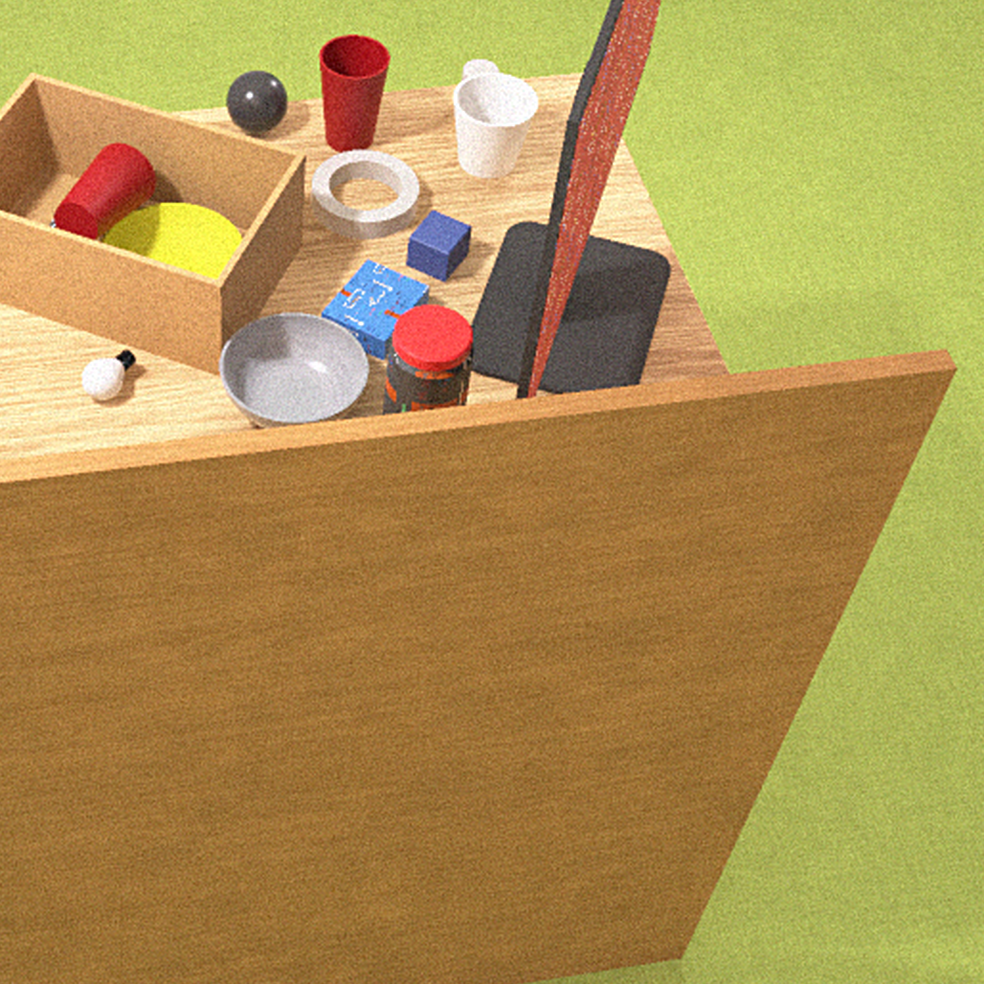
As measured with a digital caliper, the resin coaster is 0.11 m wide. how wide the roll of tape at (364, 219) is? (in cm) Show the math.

Depth ≈ 181.0 cm
Opposite edges: (313, 190), (417, 198)
Size in the image = √((417 - 313)² + (198 - 190)²) = 104 px
Focal length ≈ 1760 px
True size = depth × size in the image / focal length = 181.0 × 104 / 1760 = 10.7 cm
